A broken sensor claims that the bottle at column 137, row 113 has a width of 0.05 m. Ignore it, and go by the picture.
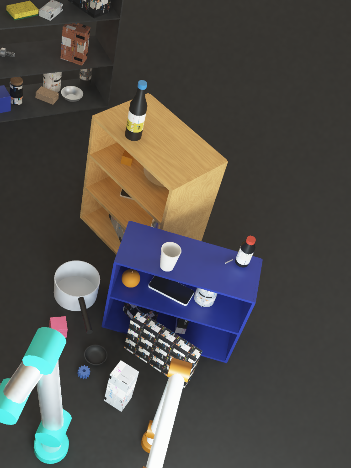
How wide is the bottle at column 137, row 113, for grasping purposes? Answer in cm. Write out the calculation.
Depth: about 230.2 cm
Edge pixels: (129, 108), (146, 112)
Span in pixels = sqrt((146 - 129)^2 + (112 - 108)^2) = 17 px
Focal length: about 670 px
True span = depth * span in pixels / focal length = 230.2 * 17 / 670 = 5.8 cm
